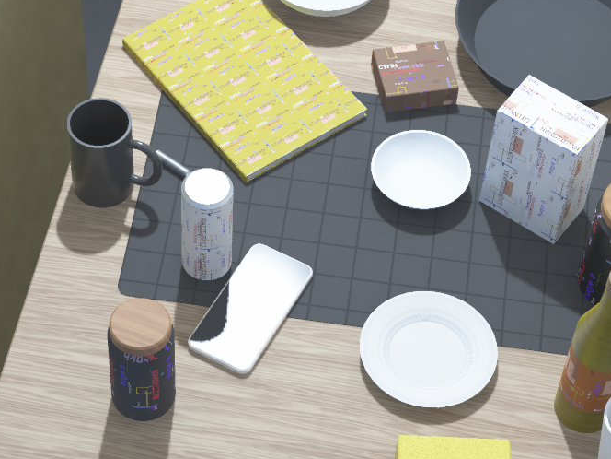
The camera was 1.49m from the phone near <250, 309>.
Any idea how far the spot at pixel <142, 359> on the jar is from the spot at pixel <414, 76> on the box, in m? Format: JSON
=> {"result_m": 0.41}
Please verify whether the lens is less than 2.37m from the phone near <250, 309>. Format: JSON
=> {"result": true}
